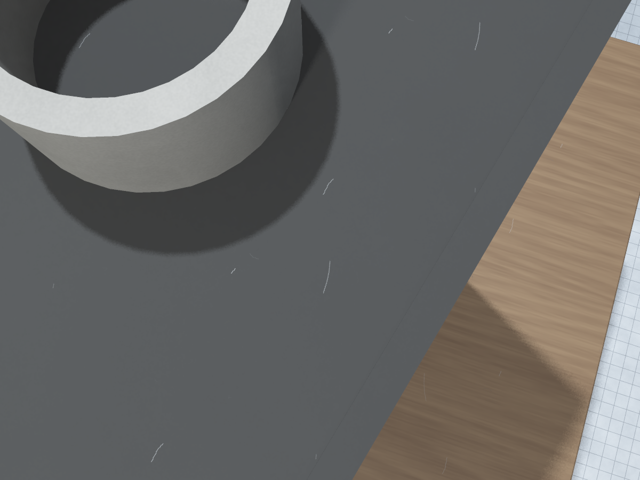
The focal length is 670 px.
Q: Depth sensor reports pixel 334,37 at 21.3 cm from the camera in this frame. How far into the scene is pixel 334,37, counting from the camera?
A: 21.3 cm from the camera.
